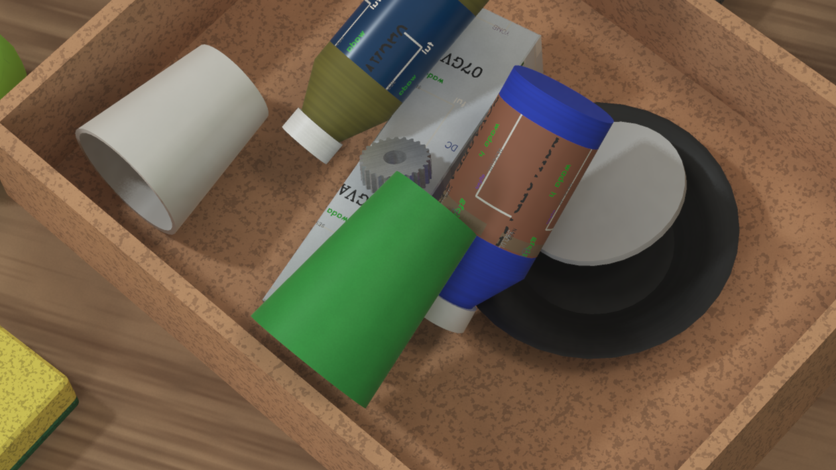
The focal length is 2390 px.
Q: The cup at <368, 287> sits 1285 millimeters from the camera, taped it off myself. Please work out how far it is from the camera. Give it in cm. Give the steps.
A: Distance from the camera = 128.5 cm (your figure)
There's nothing to calculate: the depth is 128.5 cm.
